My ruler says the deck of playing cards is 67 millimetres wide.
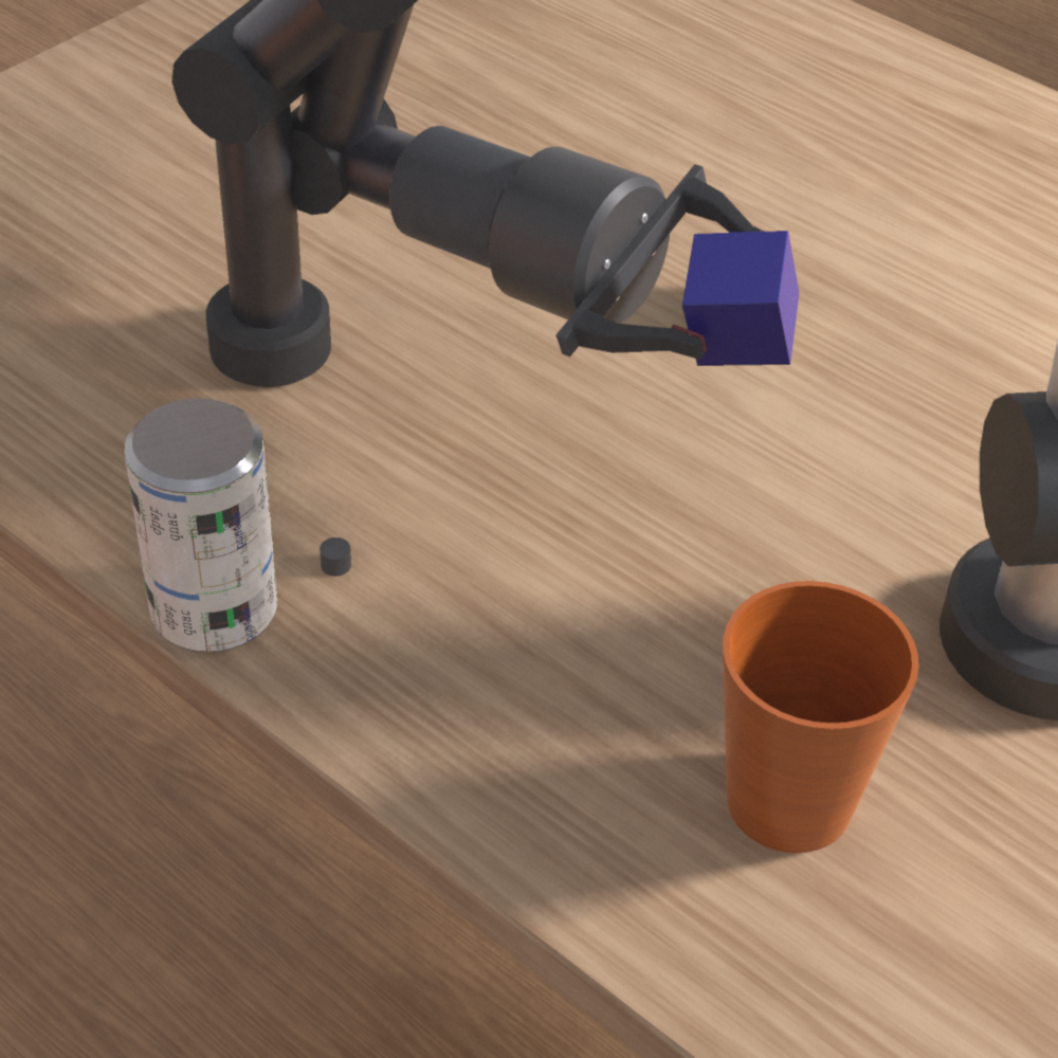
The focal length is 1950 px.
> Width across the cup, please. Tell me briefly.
Just about 78 millimetres.
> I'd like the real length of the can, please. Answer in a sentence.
It's 132 millimetres long.
